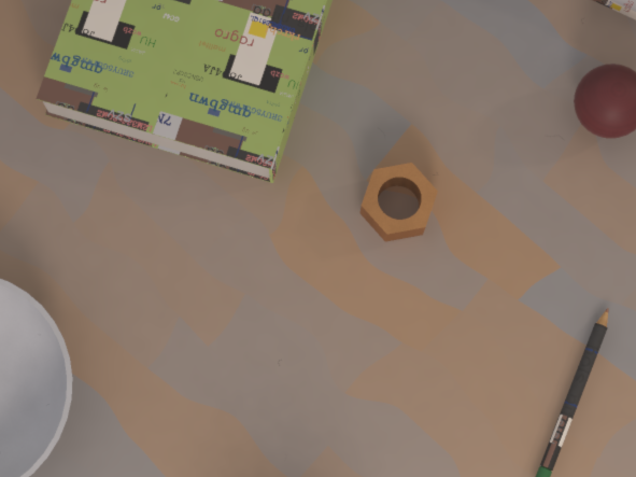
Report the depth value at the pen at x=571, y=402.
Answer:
The camera is separated from the pen at x=571, y=402 by 0.84 m.
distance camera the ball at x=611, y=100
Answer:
Measured from the camera, the ball at x=611, y=100 is 0.842 m away.
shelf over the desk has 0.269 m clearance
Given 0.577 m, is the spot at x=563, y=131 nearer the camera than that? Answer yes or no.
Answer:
No
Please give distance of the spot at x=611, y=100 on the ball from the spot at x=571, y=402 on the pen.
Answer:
In the real scene, the spot at x=611, y=100 on the ball and the spot at x=571, y=402 on the pen are separated by 0.17 m, point to point.
